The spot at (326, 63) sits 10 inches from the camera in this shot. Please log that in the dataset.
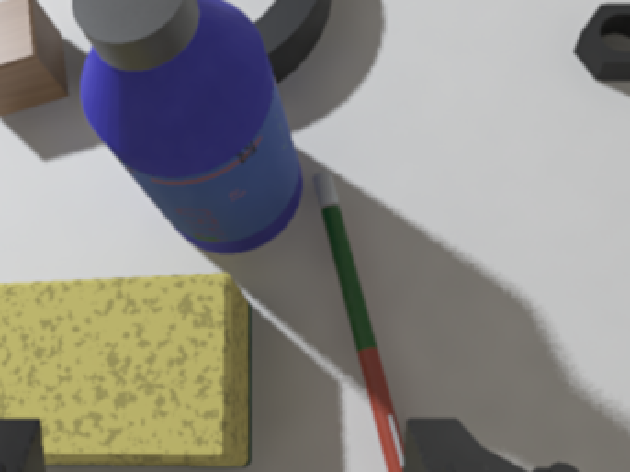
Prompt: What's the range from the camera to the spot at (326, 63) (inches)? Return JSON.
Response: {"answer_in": 10}

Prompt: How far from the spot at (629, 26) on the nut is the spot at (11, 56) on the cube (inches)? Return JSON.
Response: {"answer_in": 7.7}

